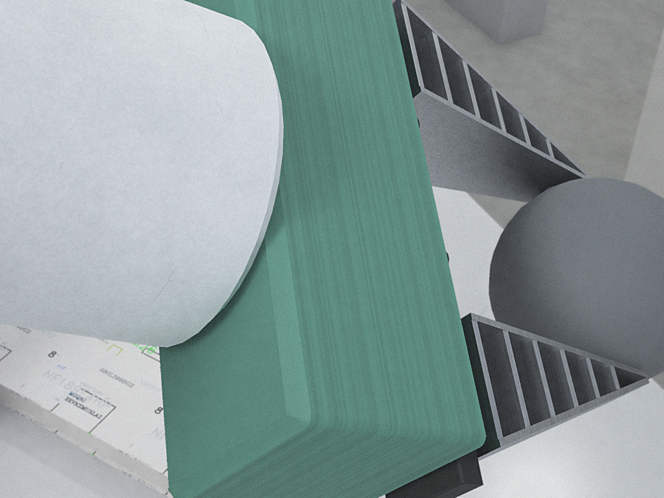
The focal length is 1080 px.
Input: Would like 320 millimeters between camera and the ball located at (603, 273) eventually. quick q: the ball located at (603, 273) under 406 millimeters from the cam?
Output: Yes
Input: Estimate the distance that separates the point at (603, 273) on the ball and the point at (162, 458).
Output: That's roughly 317 millimeters.
